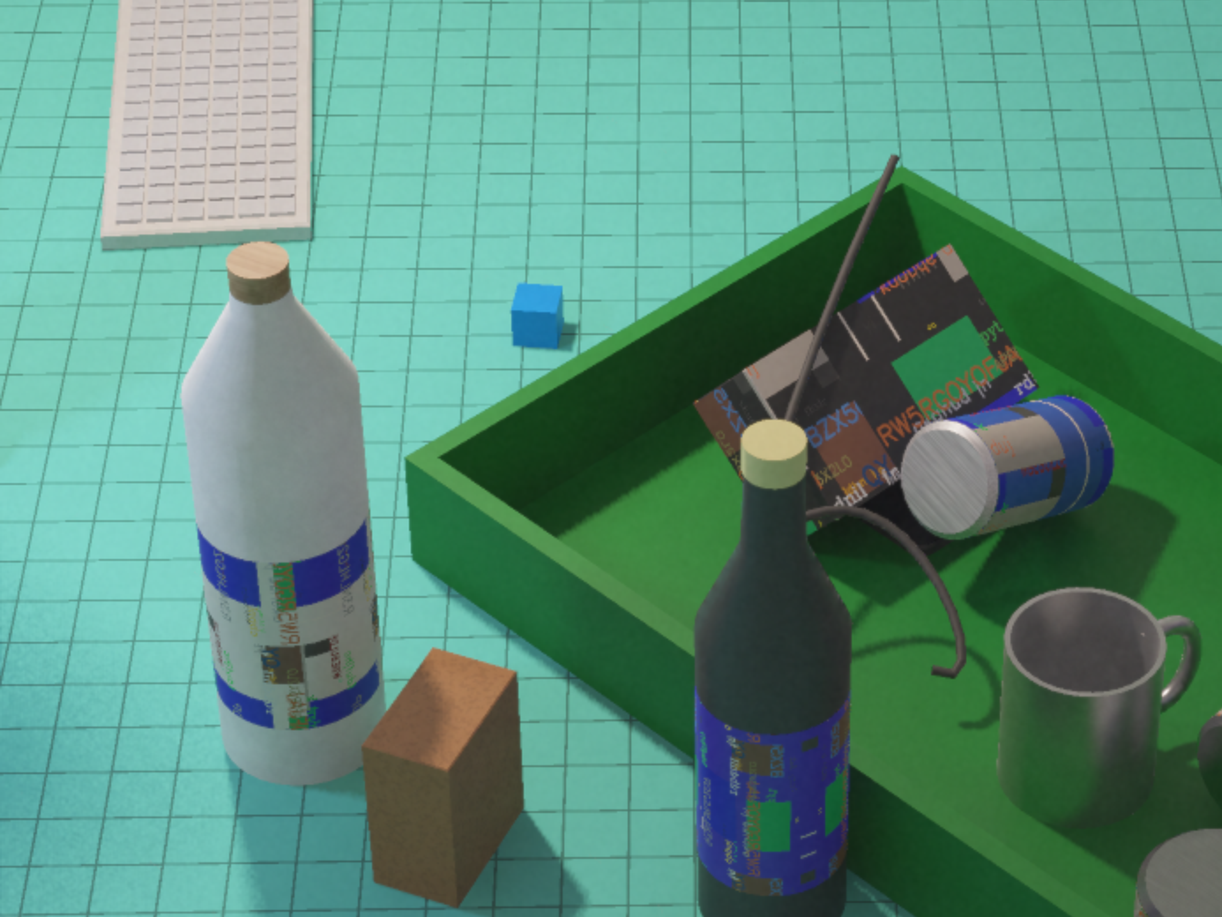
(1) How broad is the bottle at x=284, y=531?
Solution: 9 centimetres
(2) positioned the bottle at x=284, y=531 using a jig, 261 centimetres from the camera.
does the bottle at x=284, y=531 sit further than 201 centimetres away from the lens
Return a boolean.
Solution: true
